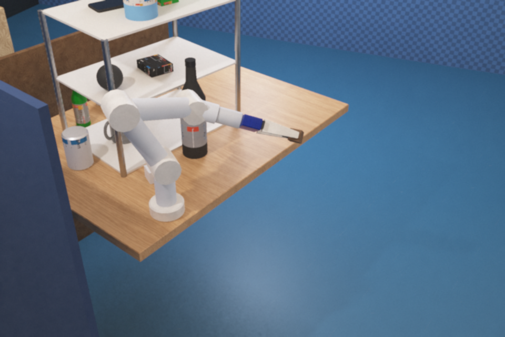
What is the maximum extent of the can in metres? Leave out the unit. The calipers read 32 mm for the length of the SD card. 0.12
